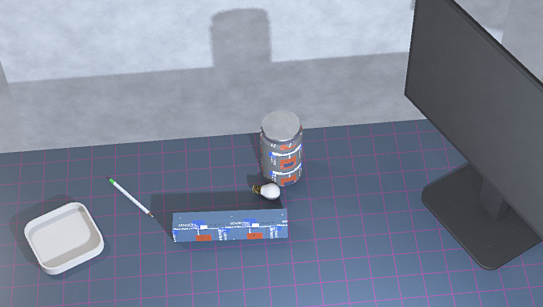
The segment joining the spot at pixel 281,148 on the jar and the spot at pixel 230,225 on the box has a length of 0.18 m.
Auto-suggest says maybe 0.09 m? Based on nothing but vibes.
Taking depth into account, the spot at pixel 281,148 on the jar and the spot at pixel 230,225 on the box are 0.18 m apart.
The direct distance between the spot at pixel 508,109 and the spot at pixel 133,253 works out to 0.76 m.
